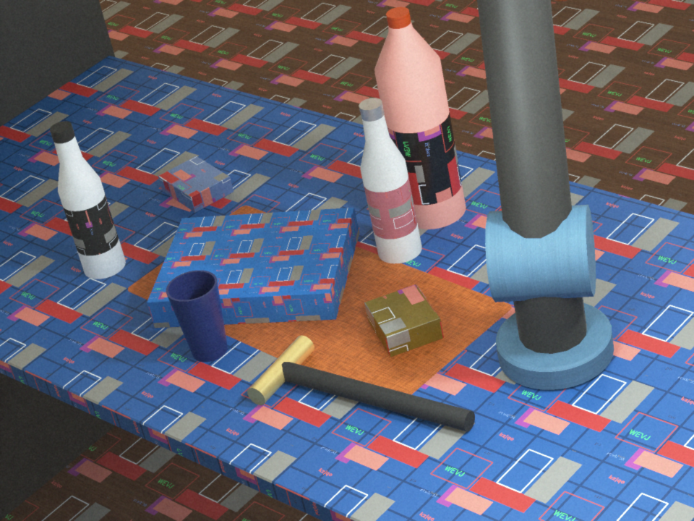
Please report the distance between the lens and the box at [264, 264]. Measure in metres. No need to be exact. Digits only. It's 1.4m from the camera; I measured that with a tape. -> 1.4
